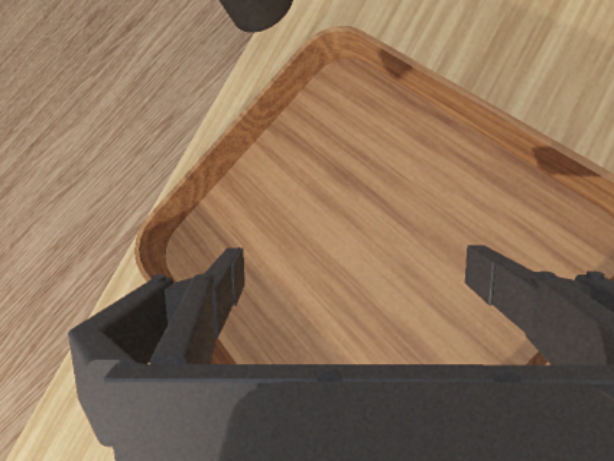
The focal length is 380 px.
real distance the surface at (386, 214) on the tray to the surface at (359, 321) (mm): 64
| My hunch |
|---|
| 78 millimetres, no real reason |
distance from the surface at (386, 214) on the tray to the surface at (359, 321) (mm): 64
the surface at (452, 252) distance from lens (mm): 212
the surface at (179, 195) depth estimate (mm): 252
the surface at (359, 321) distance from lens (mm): 219
